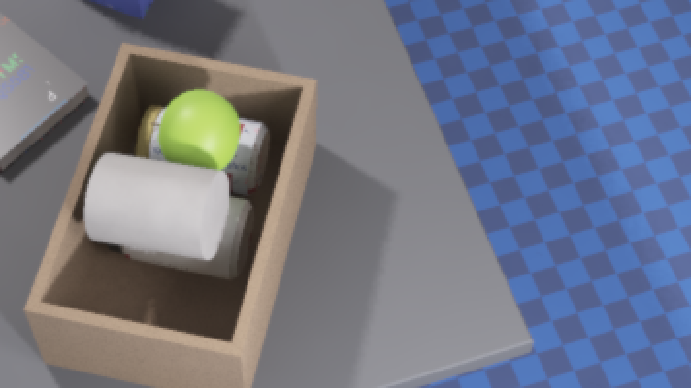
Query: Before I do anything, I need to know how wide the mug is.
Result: Maybe 0.08 metres.
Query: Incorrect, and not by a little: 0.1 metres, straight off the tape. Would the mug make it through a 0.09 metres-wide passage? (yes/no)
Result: no
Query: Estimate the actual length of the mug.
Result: It's 0.16 metres long.
